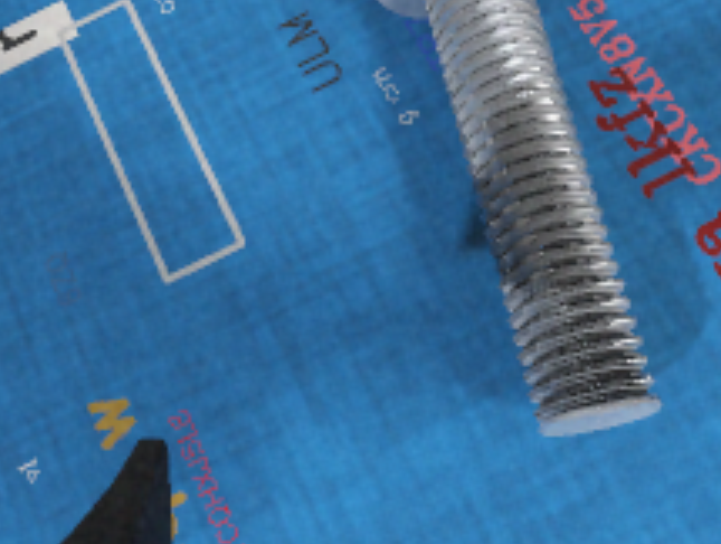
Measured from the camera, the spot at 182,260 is 0.181 metres away.
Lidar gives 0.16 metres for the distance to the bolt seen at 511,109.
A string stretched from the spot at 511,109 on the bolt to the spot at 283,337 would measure 0.063 metres.
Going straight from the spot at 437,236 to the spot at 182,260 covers 0.053 metres.
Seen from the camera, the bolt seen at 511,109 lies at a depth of 0.16 metres.
